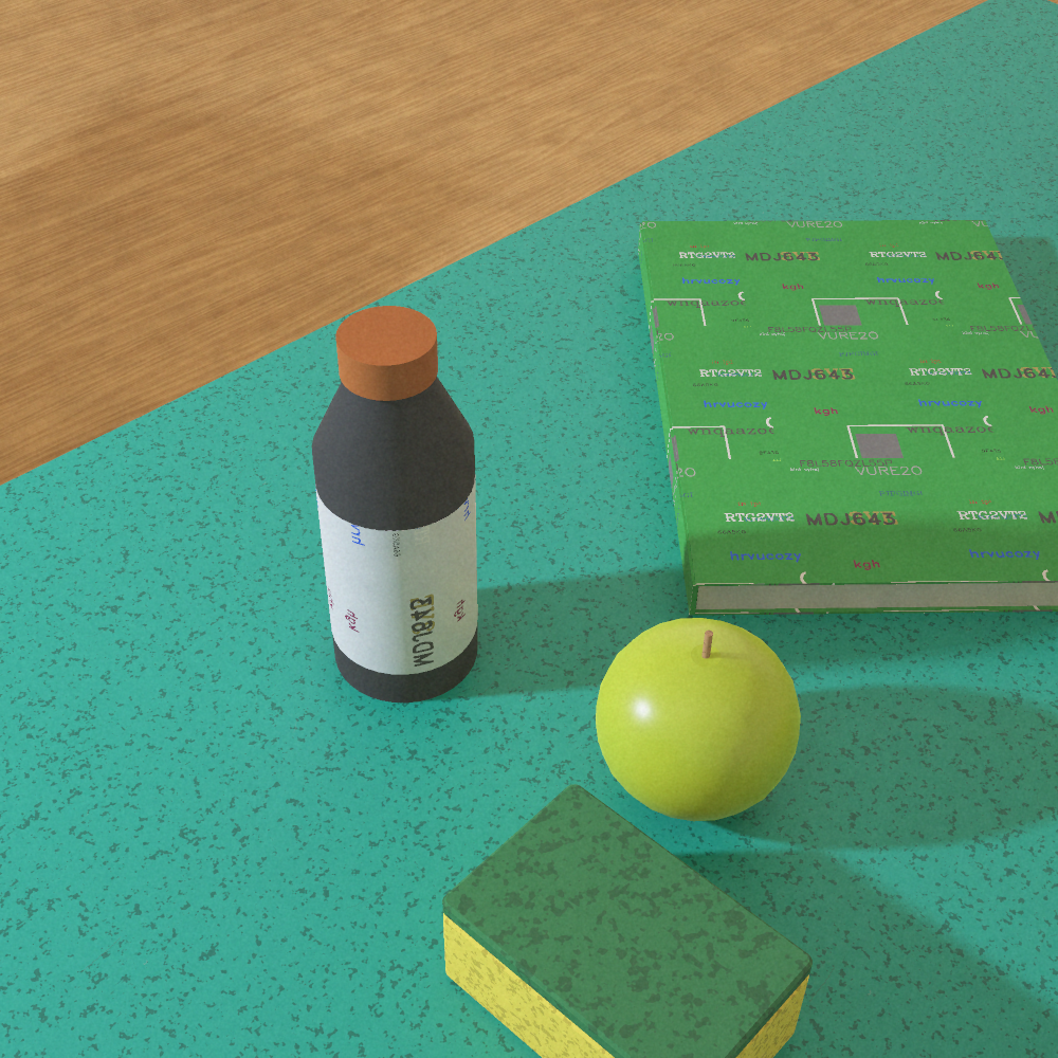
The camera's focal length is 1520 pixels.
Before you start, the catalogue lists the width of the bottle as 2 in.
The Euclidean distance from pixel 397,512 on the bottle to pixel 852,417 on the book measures 9 in.
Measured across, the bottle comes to 2 in.
